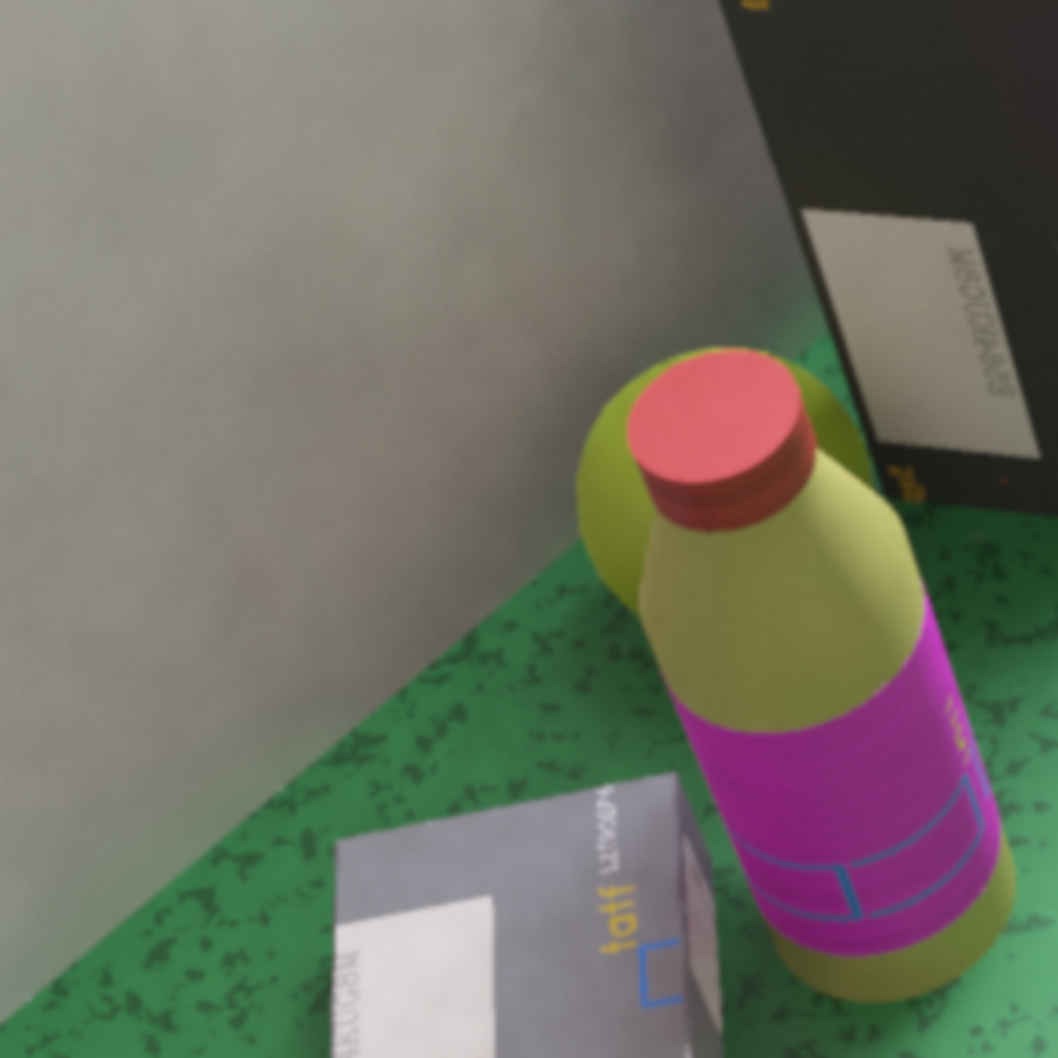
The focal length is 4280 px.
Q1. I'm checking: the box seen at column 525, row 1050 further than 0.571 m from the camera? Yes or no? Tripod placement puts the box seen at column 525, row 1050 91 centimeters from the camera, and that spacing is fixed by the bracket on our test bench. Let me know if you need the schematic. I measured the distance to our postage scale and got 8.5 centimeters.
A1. Yes

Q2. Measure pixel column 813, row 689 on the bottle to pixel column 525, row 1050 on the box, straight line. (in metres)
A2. 0.111 m

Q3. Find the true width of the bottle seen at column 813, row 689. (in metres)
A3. 0.054 m wide.

